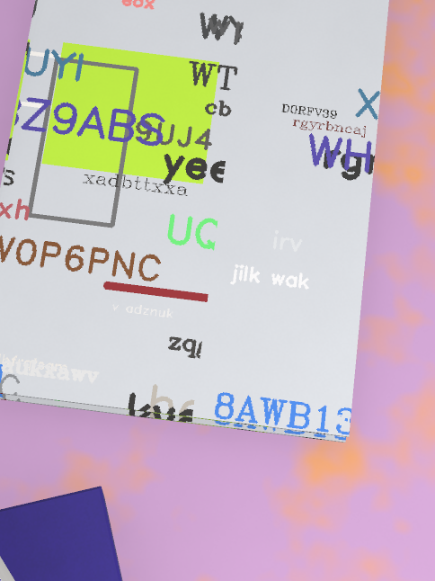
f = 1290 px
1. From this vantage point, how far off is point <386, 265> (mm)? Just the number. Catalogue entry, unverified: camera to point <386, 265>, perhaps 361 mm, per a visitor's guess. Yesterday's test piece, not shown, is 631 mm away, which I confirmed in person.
417
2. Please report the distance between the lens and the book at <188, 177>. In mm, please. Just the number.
415
